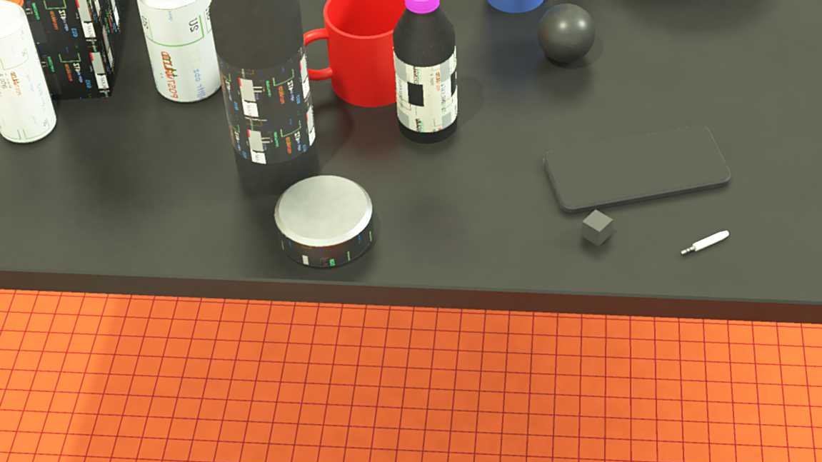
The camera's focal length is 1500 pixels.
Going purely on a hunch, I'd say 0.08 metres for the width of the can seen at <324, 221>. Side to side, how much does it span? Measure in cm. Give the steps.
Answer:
Distance ≈ 129.9 cm
Edges: (277, 227), (372, 215)
Span in pixels = √((372 − 277)² + (227 − 215)²) = 96 px
True span = distance × span in pixels / focal length = 129.9 × 96 / 1500 = 8.3 cm
